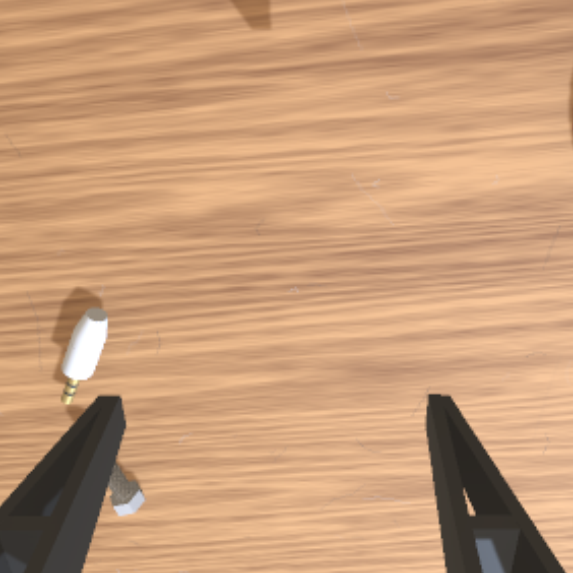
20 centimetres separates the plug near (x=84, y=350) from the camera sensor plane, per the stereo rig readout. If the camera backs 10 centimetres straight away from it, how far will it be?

Going by the figure you gave, it's 30 centimetres.

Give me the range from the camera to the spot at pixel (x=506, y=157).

That's 17 centimetres.

